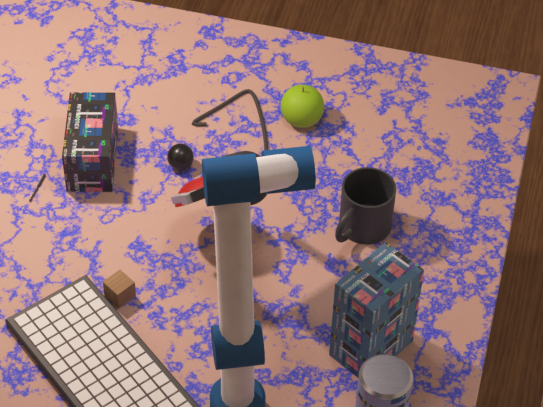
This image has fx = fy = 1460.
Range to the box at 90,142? 6.9 feet from the camera.
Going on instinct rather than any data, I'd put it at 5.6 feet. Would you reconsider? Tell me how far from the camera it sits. Looks like 6.9 feet.
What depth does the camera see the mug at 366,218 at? Approximately 6.7 feet.
